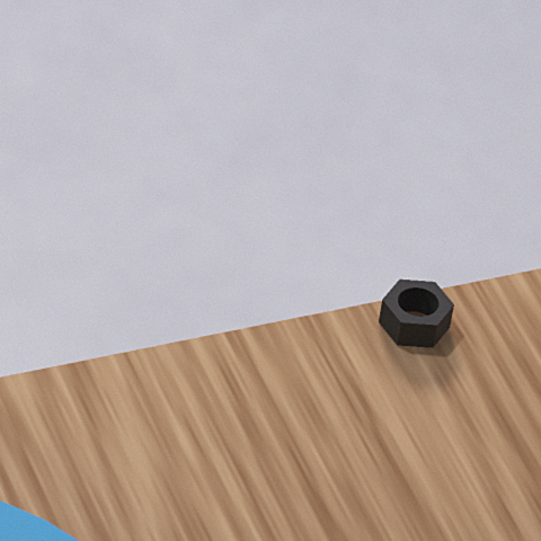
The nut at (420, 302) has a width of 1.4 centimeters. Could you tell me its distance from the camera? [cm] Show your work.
Real span ≈ 1.4 cm, as given
Endpoints: (380, 310), (451, 316)
Apparent span = √((451 - 380)² + (316 - 310)²) = 71 px
Focal length ≈ 3670 px
Distance = focal length × real span / apparent span = 3670 × 1.4 / 71 = 72.4 cm
